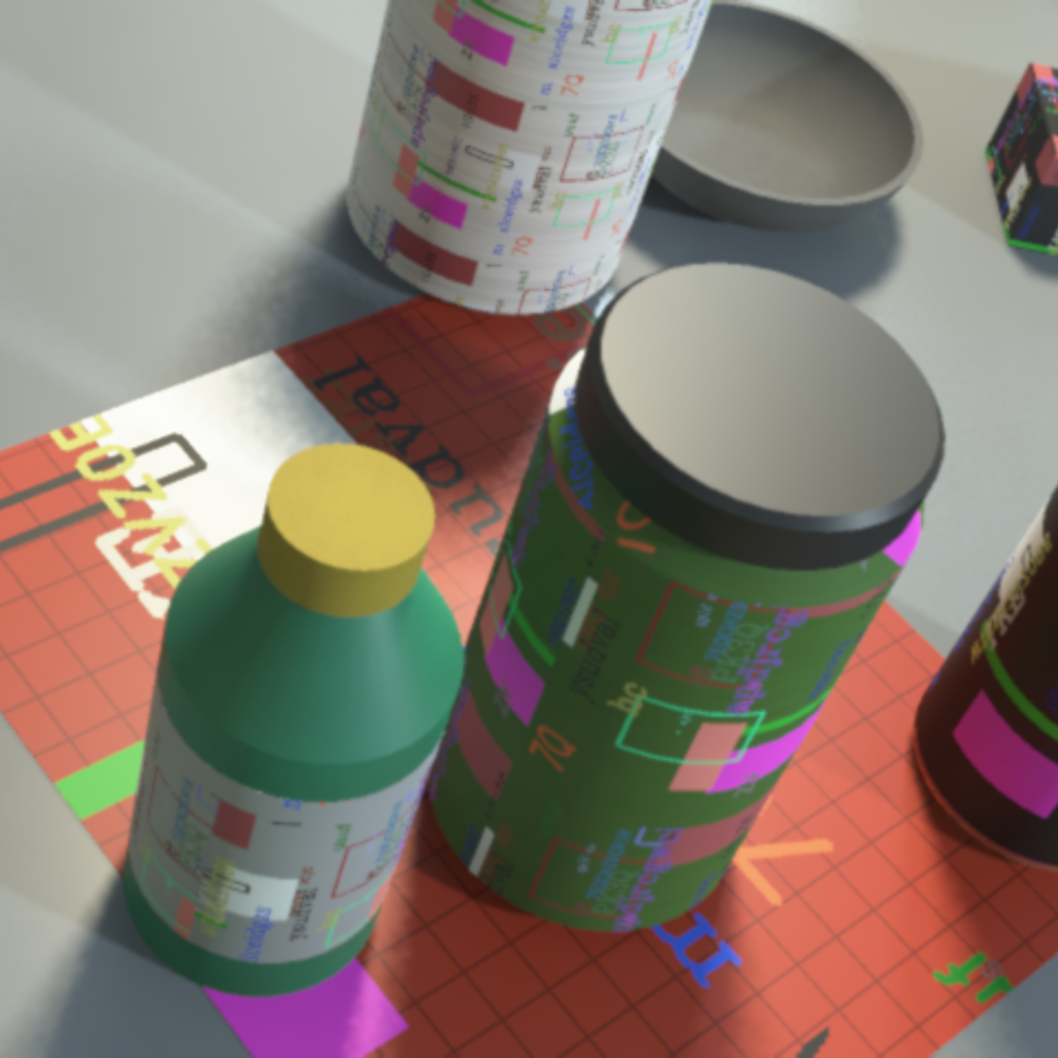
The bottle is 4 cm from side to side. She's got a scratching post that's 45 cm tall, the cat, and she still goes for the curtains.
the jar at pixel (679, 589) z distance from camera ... 26 cm
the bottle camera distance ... 26 cm
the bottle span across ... 4 cm
